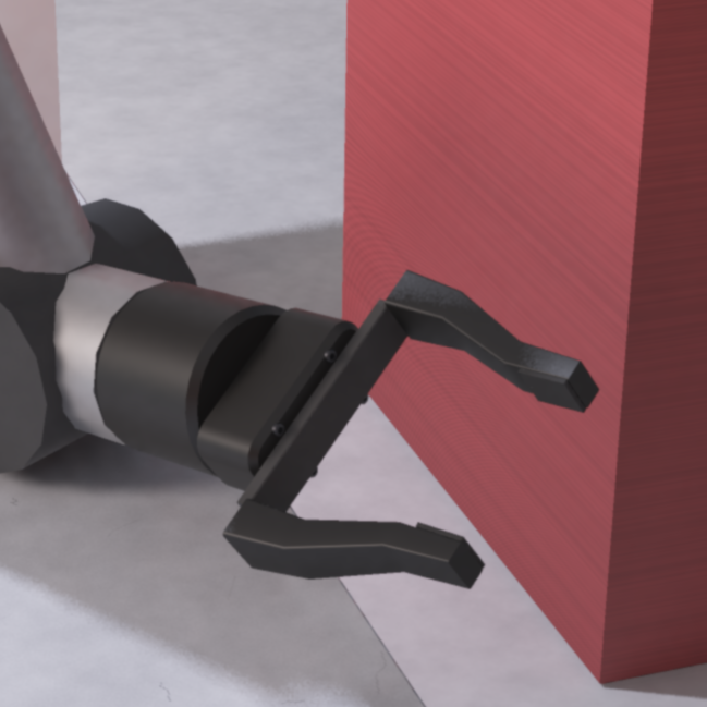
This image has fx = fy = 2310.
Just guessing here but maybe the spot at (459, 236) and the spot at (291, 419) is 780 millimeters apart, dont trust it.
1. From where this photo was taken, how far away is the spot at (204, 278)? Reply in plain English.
Maybe 2773 millimeters.
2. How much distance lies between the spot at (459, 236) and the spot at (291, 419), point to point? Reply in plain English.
1369 millimeters
